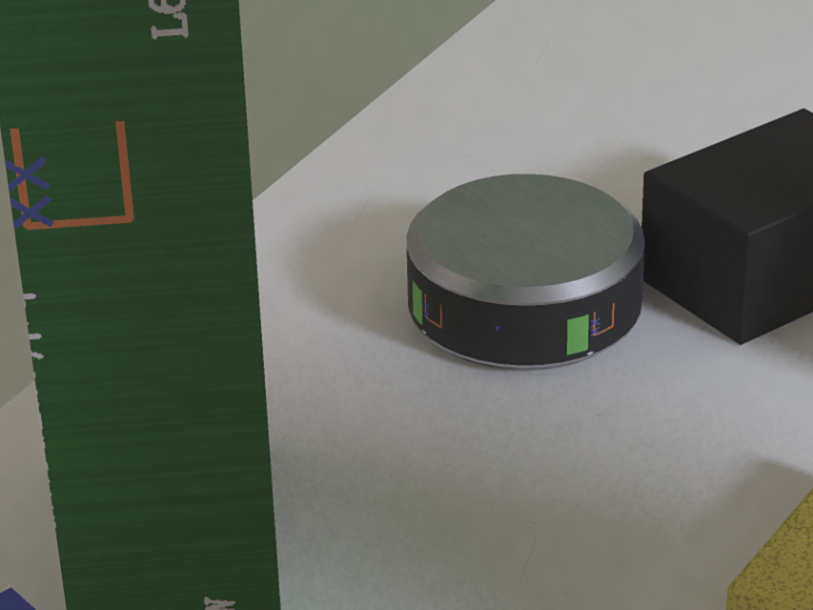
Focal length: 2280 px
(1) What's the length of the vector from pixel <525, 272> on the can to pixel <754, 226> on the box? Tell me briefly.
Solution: Somewhere around 8 centimetres.
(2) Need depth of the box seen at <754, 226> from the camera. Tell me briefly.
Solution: Roughly 78.8 centimetres.
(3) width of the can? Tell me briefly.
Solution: Around 8.3 centimetres, I'd say.
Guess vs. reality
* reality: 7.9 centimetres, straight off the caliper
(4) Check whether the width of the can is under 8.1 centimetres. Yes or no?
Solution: yes
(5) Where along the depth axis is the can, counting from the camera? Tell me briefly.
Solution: 75.3 centimetres.
